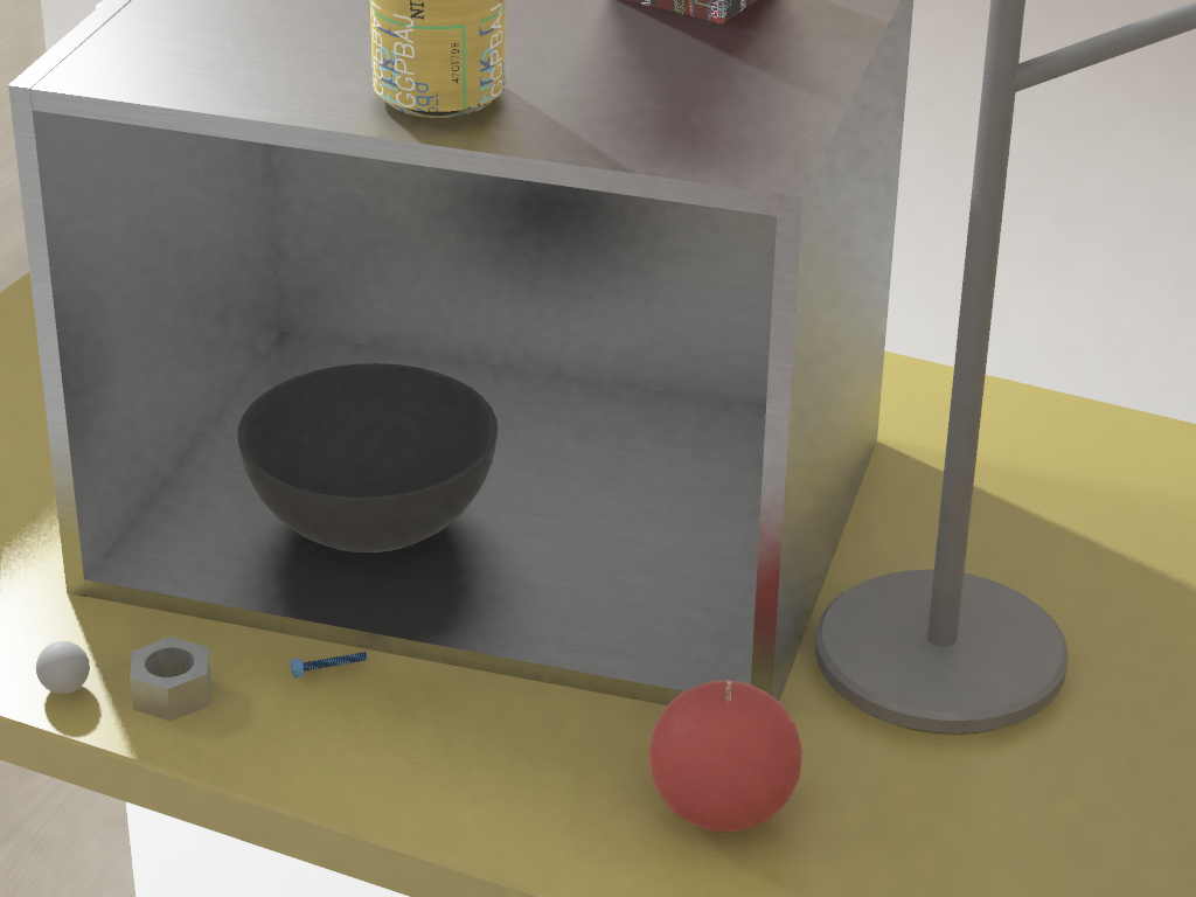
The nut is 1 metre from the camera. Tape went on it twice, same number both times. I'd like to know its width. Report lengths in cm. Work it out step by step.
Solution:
Distance from the camera = 100.0 cm (as stated)
Opposite edges: (130, 678), (210, 678)
Apparent span = 210 - 130 = 80 px
Focal length ≈ 2630 px
Real span = distance from the camera * apparent span / focal length = 100.0 * 80 / 2630 = 3.0 cm
